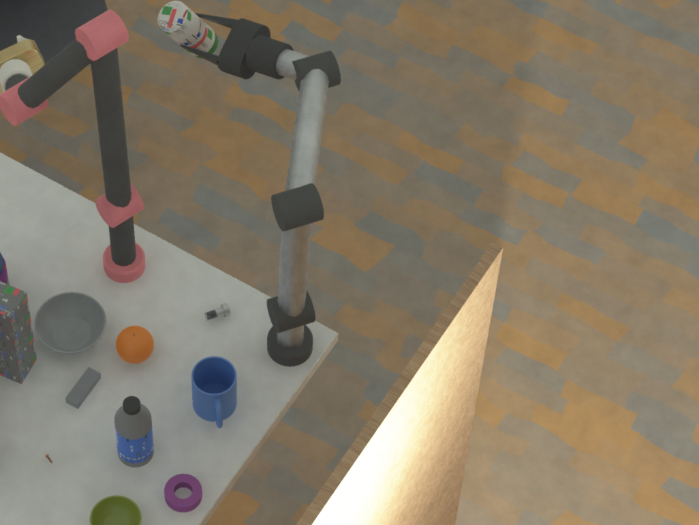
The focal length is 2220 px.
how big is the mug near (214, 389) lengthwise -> 0.12 m
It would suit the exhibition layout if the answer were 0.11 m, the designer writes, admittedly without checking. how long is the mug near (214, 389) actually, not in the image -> 0.12 m
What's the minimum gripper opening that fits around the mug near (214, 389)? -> 0.08 m
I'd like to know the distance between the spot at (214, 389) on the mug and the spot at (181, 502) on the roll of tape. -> 0.24 m
